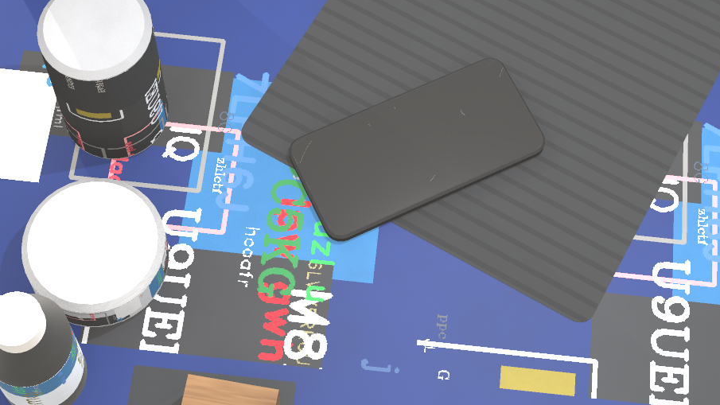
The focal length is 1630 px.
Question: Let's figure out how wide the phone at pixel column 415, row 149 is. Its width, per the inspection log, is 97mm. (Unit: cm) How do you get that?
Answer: Actual size ≈ 9.7 cm (from the question)
Answer: 9.7 cm
